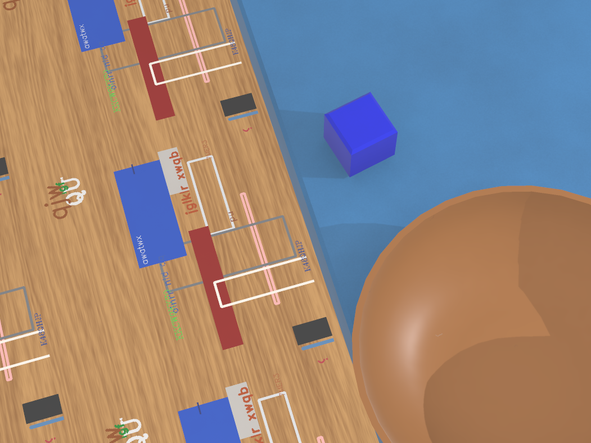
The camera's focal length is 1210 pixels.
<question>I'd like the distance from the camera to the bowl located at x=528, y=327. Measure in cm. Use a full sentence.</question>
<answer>The bowl located at x=528, y=327 has a depth from the camera of 54.9 cm.</answer>
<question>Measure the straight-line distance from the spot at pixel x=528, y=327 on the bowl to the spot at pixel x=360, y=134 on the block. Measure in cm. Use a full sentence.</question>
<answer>The vector from the spot at pixel x=528, y=327 on the bowl to the spot at pixel x=360, y=134 on the block has a length of 11.8 cm.</answer>
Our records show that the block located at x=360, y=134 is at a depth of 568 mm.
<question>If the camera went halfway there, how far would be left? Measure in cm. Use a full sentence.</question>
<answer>Going by the figure you gave, it's 28.4 cm.</answer>
